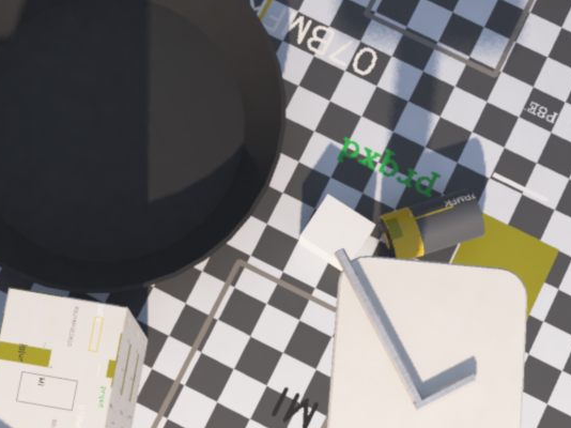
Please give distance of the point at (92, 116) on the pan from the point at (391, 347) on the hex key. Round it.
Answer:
35 cm
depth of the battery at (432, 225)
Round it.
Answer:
88 cm
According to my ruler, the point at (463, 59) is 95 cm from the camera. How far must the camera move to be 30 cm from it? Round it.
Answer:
65 cm
